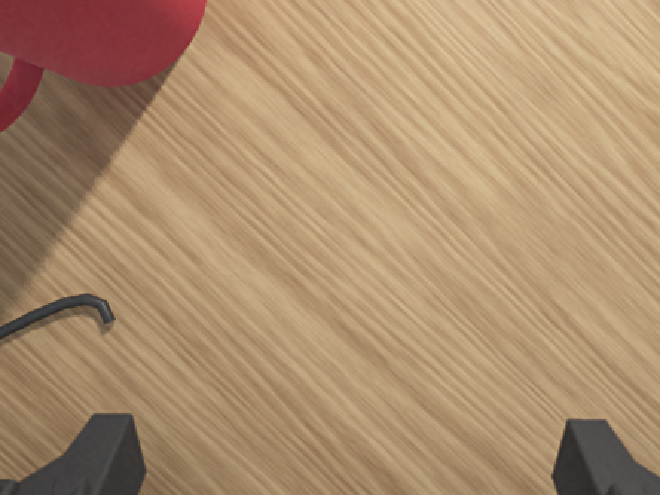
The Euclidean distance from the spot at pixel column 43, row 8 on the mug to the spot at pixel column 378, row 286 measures 15 cm.
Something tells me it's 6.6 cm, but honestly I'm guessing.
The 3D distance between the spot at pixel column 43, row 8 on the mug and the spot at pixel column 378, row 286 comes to 15 cm.
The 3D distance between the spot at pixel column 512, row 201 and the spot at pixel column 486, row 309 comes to 4.5 cm.
